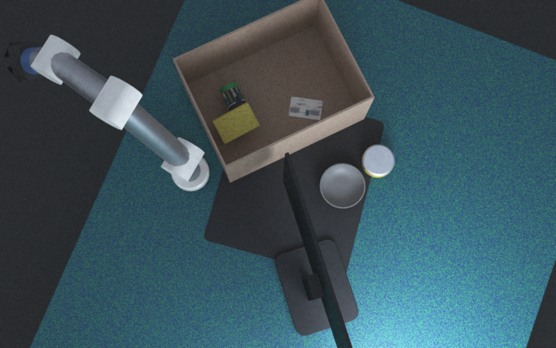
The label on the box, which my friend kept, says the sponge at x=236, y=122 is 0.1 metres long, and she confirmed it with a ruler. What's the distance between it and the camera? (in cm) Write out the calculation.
Real size ≈ 10.0 cm (given)
Endpoints: (218, 132), (253, 113)
Size in pixels = √((253 - 218)² + (132 - 113)²) = 40 px
Focal length ≈ 760 px
Distance from the camera = focal length × real size / size in pixels = 760 × 10.0 / 40 = 190.0 cm
